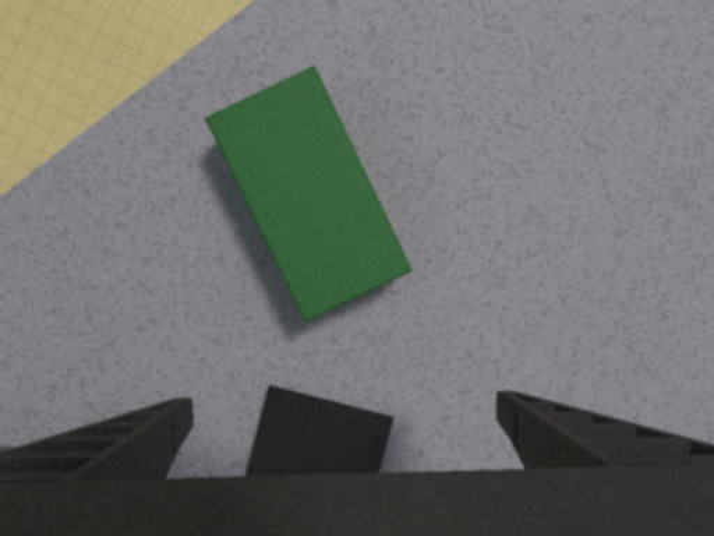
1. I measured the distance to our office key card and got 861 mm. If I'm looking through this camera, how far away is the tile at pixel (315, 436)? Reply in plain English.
The range from the camera to the tile at pixel (315, 436) is 212 mm.
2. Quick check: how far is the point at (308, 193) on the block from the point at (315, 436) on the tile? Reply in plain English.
Measured in 3D, the distance from the point at (308, 193) on the block to the point at (315, 436) on the tile is 103 mm.
